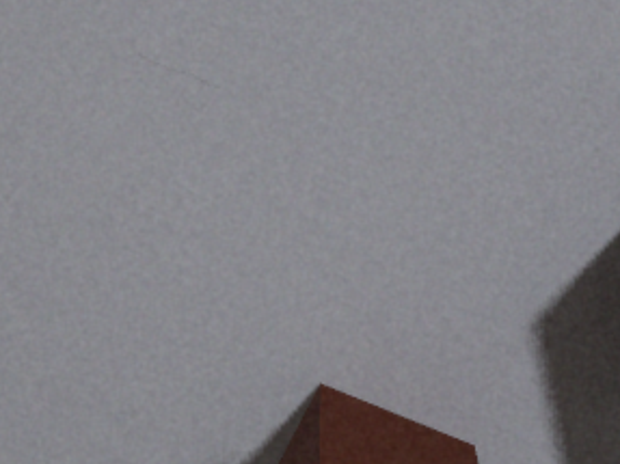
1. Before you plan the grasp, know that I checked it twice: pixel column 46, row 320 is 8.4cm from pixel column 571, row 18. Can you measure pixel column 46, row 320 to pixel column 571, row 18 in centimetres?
8.4cm
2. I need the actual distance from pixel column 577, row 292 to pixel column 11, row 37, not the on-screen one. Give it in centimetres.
Approx. 8.5cm
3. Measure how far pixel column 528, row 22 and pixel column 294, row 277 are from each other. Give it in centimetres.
Approx. 4.7cm
